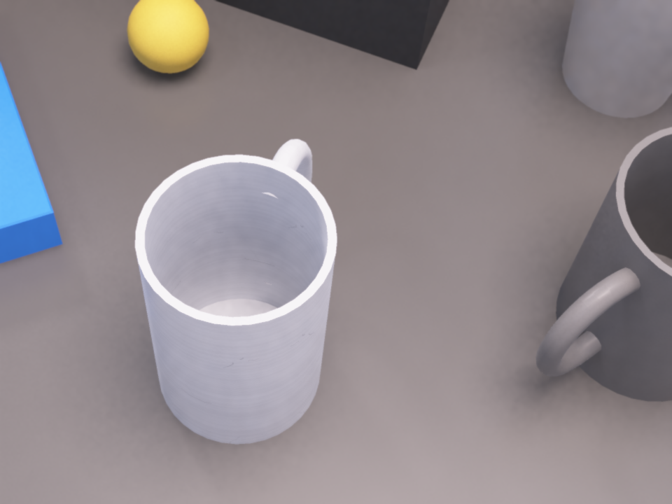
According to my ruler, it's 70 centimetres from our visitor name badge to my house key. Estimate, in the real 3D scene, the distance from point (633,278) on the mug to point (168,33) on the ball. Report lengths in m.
Approx. 0.247 m.
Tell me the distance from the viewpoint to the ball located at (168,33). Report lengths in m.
Approx. 0.511 m.
